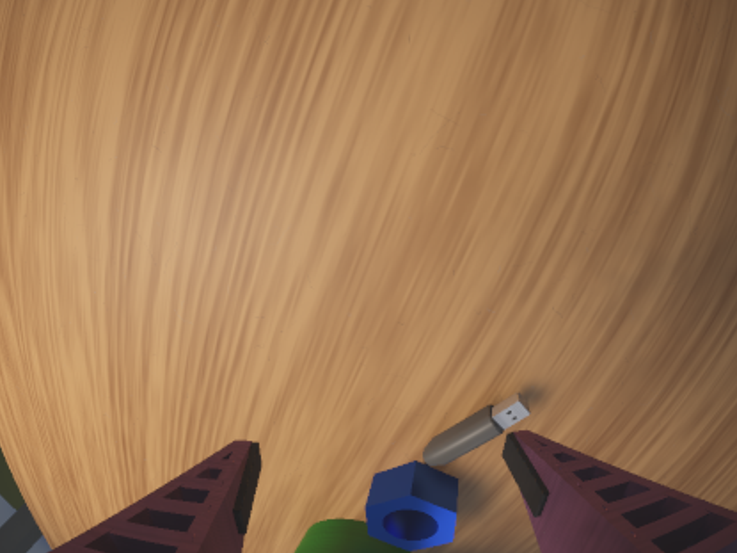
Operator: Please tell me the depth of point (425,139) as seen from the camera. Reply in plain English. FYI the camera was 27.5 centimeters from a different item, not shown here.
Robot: Its depth is about 11.8 centimeters.
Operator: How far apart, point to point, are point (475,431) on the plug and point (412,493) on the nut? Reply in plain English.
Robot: About 3.7 centimeters, straight-line.
